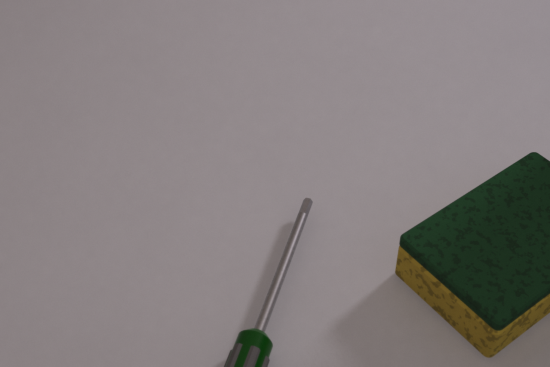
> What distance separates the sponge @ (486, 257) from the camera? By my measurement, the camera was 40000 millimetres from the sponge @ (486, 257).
About 313 millimetres, going by the photo. Is 40000 millimetres a typo?
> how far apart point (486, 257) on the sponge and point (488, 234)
Approximately 12 millimetres.
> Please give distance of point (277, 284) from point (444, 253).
Approximately 72 millimetres.
